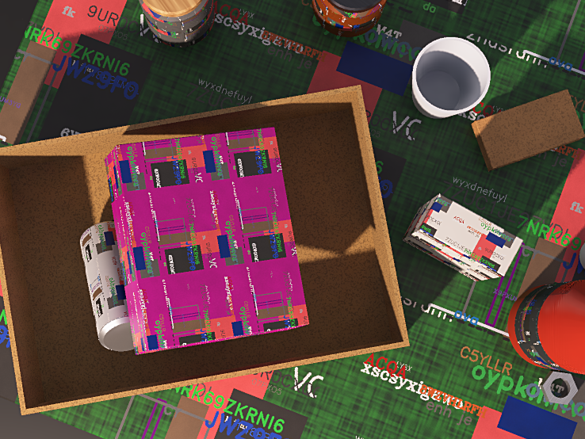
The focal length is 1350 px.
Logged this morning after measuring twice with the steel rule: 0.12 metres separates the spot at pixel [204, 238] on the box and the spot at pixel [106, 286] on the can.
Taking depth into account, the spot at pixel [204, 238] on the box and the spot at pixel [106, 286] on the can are 0.12 metres apart.
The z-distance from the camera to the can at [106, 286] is 1.27 metres.
